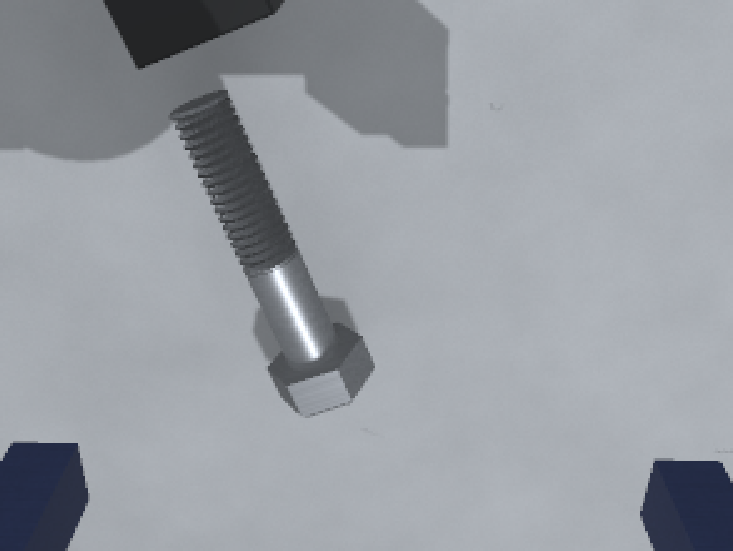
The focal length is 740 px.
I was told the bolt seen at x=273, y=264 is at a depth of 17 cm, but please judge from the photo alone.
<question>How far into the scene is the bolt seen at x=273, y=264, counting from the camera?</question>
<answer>around 19 cm</answer>
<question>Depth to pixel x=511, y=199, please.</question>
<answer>around 20.4 cm</answer>
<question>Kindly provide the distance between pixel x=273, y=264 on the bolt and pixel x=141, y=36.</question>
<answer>around 6.4 cm</answer>
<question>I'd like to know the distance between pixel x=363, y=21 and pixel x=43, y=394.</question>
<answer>around 14.7 cm</answer>
